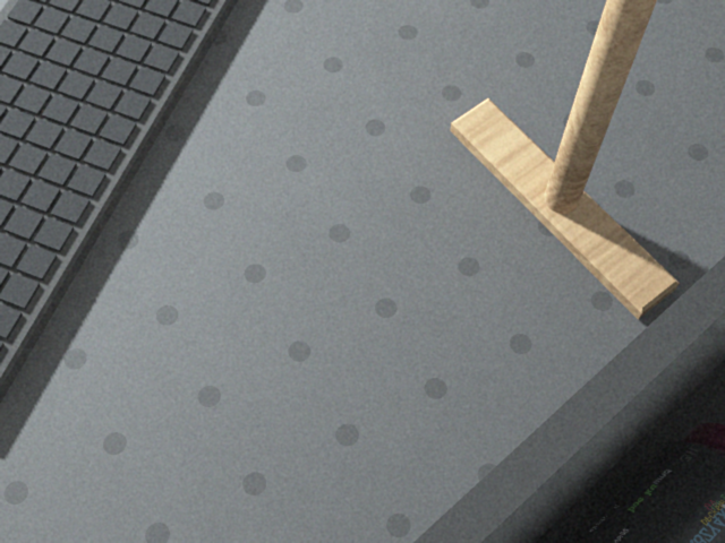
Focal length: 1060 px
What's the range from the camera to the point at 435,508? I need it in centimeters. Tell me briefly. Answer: Looks like 54.3 centimetres.
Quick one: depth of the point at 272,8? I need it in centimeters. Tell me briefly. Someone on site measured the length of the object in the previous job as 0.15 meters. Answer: The depth is 69 centimetres.
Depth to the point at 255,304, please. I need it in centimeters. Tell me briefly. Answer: Roughly 59.4 centimetres.
